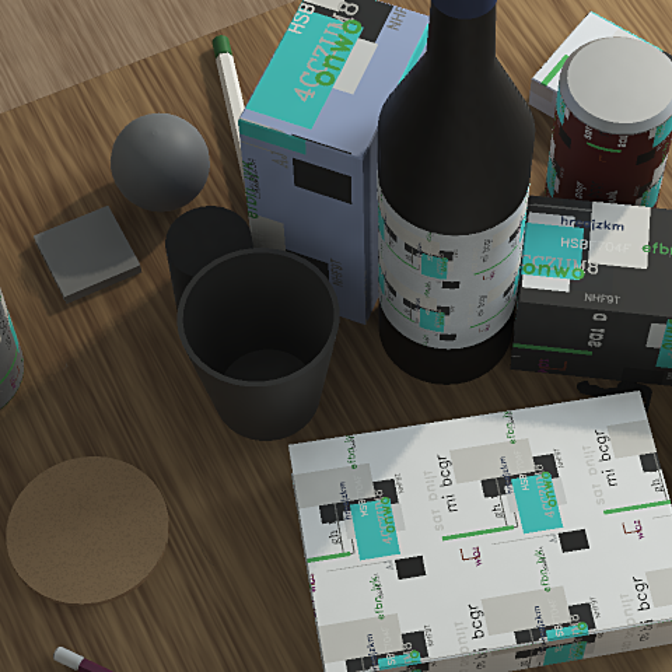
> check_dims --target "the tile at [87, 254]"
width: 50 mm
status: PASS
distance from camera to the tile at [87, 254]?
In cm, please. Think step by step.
Actual size ≈ 5.0 cm (your figure)
Endpoints: (50, 269), (124, 238)
Size in pixels = sqrt((124 - 50)^2 + (269 - 238)^2) = 80 px
Focal length ≈ 1850 px
Depth = focal length * actual size / size in pixels = 1850 * 5.0 / 80 = 115.6 cm
